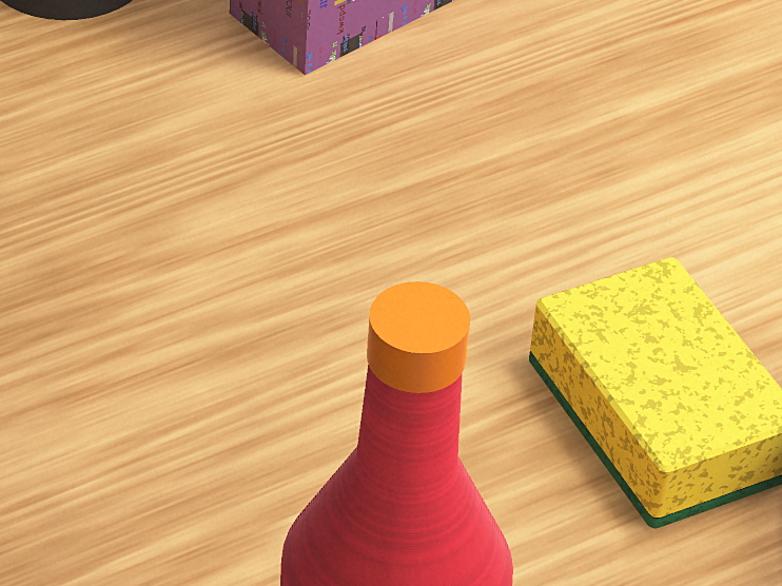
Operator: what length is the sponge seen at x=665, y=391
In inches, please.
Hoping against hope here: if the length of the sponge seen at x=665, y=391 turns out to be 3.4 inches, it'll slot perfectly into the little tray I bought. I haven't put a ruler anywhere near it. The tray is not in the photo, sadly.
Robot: It comes to about 4.6 inches.
